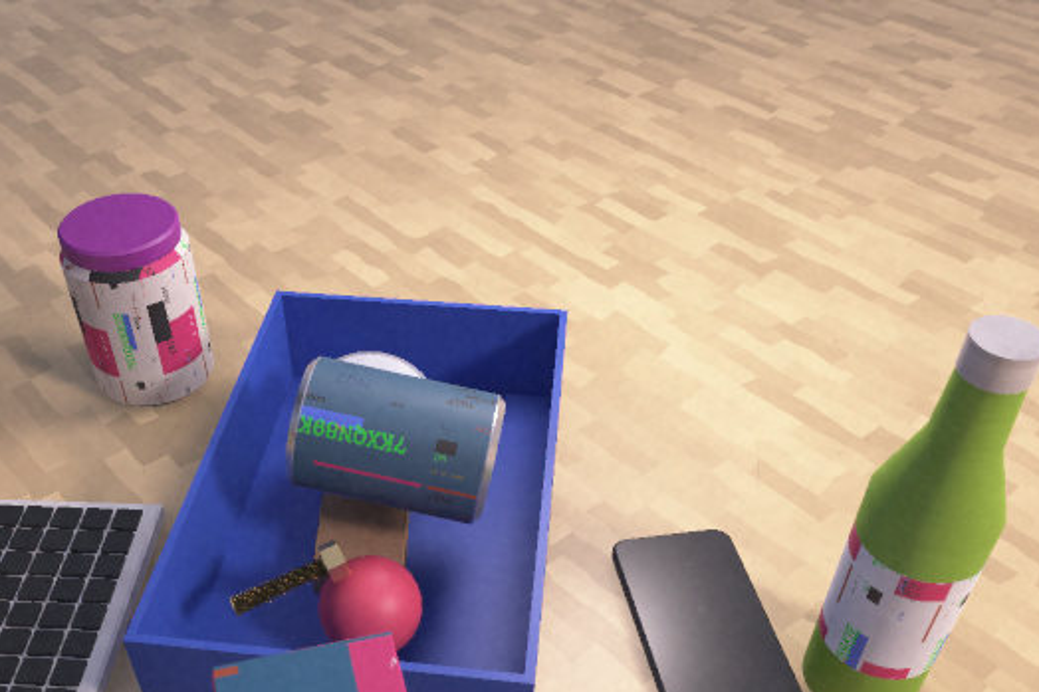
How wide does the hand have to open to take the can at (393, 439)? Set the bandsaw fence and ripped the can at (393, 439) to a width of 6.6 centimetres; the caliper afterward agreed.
6.6 centimetres.
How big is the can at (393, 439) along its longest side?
10.1 centimetres.
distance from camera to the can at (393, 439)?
51.5 centimetres.
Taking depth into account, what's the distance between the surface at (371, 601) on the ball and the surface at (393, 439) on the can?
8 centimetres.
